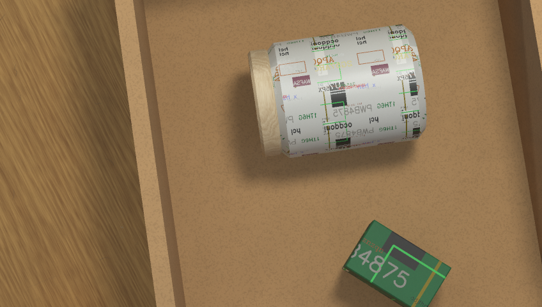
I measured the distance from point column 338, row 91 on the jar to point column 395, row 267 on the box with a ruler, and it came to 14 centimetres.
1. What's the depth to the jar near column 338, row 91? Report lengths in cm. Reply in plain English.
The camera is 105.7 centimetres from the jar near column 338, row 91.
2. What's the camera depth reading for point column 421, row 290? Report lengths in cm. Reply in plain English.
107.3 centimetres from the camera.
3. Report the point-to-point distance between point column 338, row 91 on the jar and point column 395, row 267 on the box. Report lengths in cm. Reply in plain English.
I get 14 centimetres.
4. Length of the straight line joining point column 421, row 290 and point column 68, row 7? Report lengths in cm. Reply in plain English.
36.6 centimetres
